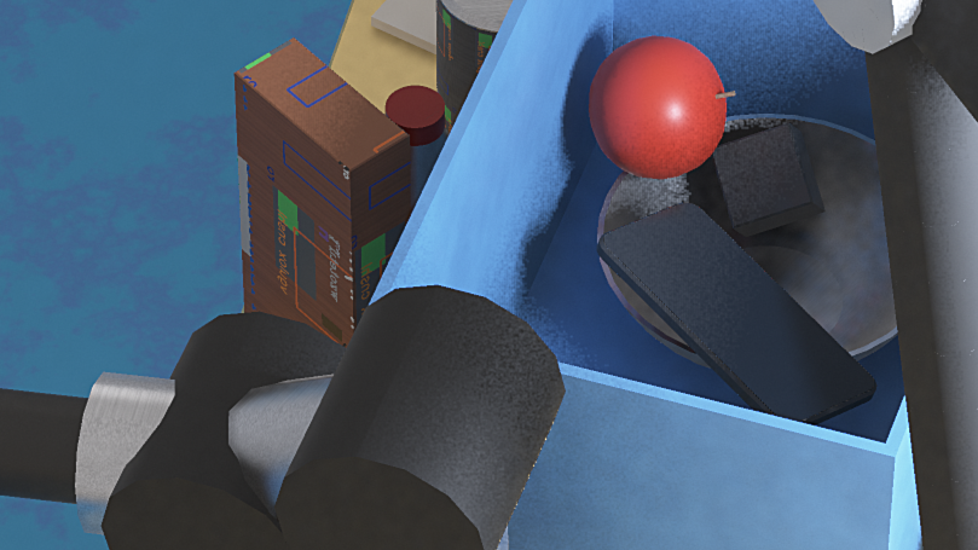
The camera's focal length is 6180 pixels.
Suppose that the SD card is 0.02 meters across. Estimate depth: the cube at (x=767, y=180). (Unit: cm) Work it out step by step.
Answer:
True span: about 4.8 cm
Edges: (723, 193), (812, 165)
Apparent span = sqrt((812 - 723)^2 + (193 - 165)^2) = 93 px
Distance from the camera = focal length * true span / apparent span = 6180 * 4.8 / 93 = 319.0 cm
